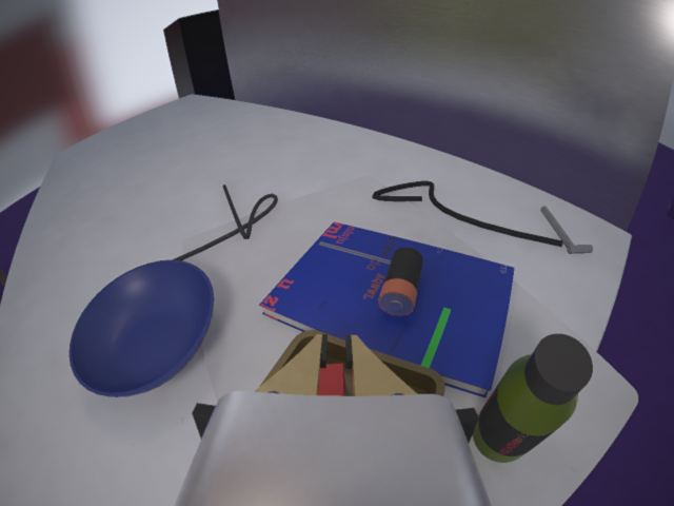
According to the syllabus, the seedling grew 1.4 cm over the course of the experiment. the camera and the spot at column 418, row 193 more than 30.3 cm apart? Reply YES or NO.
YES

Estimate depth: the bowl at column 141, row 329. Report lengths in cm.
25.1

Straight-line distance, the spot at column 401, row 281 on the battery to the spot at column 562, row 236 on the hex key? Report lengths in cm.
21.3

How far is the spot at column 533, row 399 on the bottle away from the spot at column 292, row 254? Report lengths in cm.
25

